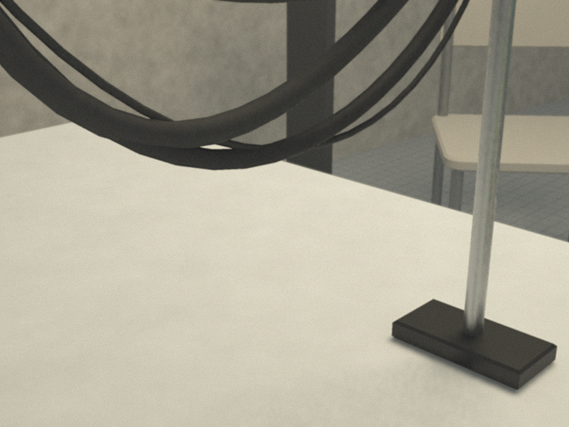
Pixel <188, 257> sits 75 cm from the camera.
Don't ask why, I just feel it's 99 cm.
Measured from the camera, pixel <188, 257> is 75 cm away.
